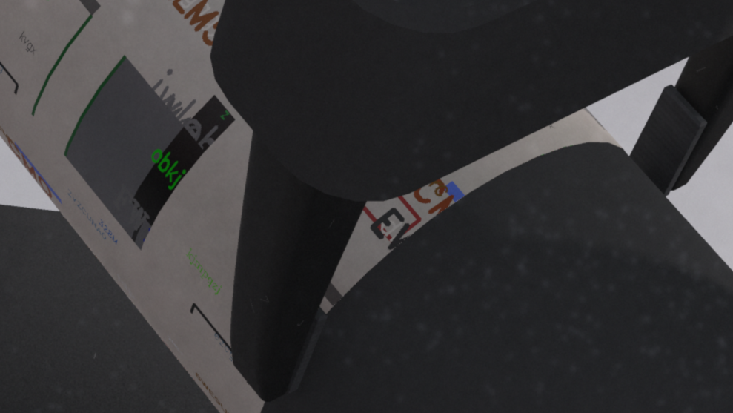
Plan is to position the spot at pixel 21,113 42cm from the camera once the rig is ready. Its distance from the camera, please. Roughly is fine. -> 53cm.
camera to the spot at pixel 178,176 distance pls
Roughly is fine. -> 51cm.
